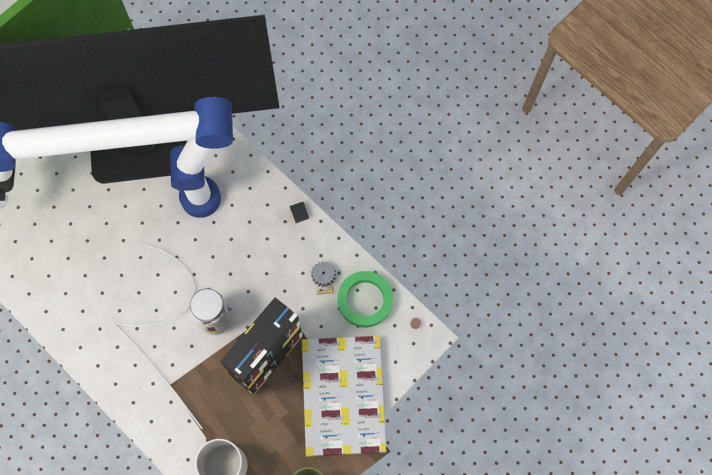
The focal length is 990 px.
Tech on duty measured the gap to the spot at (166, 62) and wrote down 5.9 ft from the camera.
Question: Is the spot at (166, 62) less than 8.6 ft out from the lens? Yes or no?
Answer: yes

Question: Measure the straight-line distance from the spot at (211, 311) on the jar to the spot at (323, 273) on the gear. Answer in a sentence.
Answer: From the spot at (211, 311) on the jar to the spot at (323, 273) on the gear it is 0.9 ft.

